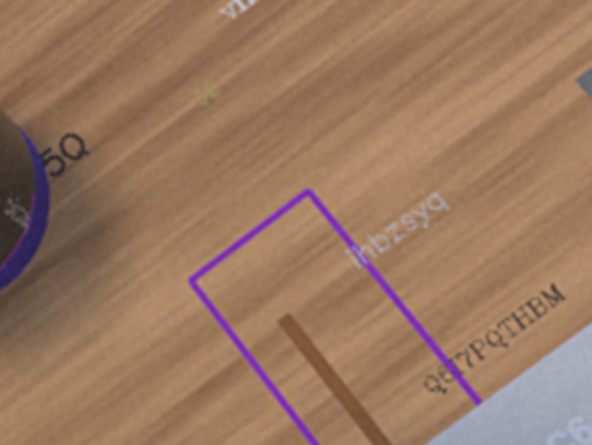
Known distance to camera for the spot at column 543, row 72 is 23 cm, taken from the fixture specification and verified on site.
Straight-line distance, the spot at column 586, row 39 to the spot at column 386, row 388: 10 cm.
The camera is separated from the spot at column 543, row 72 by 23 cm.
